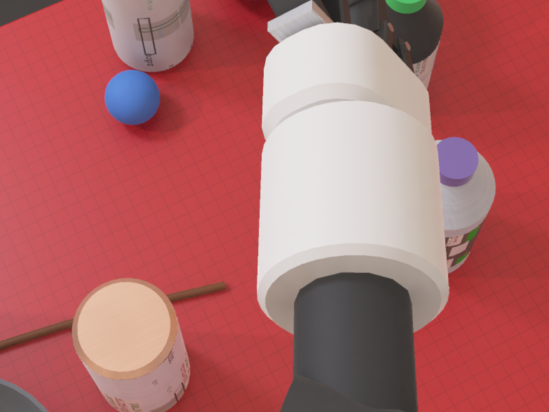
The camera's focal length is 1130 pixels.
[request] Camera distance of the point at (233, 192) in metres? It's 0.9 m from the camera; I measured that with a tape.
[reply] 0.9 m
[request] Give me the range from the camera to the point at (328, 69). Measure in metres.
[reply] approximately 0.449 m
